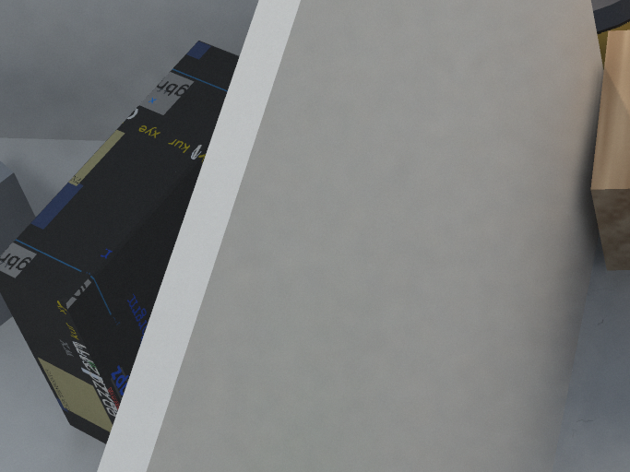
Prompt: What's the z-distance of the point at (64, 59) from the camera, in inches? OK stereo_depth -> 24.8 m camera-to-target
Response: 24.8 m can't be right. It looks like about 24.8 in.

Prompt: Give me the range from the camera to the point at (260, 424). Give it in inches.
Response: 13.5 in

